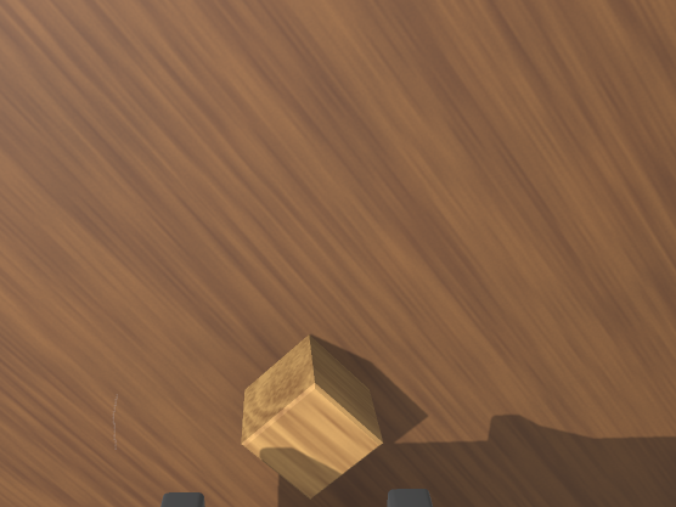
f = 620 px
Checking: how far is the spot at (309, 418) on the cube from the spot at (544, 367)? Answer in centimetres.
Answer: 8.3 centimeters
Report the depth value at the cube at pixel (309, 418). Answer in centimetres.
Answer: 17.1 centimeters
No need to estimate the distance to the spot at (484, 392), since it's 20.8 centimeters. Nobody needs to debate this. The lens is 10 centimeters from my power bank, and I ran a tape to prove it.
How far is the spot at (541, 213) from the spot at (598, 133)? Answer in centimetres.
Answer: 2.7 centimeters
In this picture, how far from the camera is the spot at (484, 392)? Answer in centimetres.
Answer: 20.8 centimeters
